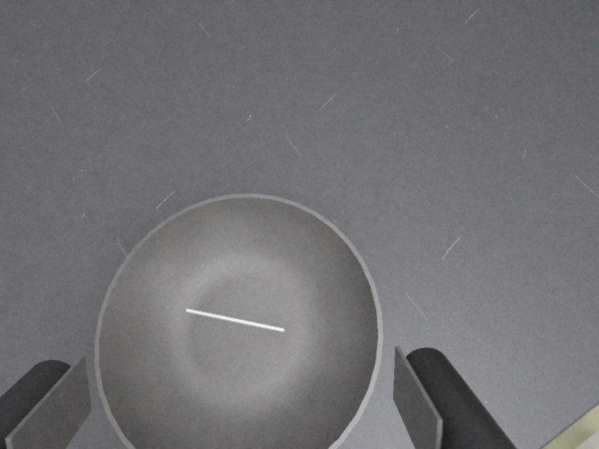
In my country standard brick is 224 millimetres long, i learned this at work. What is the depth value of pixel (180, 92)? 381 millimetres
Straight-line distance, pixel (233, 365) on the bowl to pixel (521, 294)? 210 millimetres
